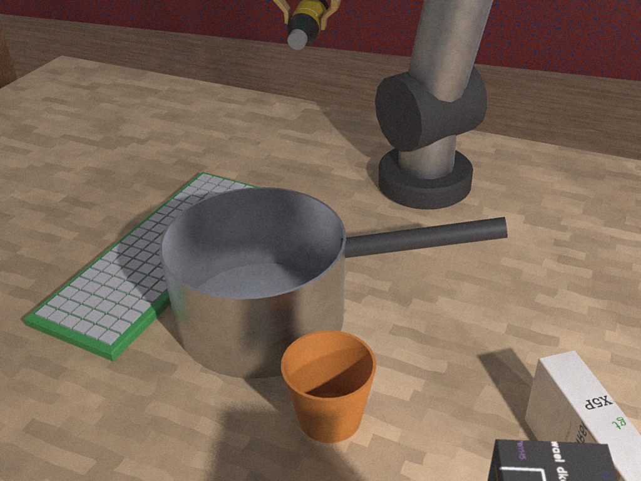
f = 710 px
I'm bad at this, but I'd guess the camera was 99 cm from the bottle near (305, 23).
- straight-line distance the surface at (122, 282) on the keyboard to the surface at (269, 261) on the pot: 18 cm.
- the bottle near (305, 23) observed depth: 116 cm.
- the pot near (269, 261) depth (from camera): 91 cm.
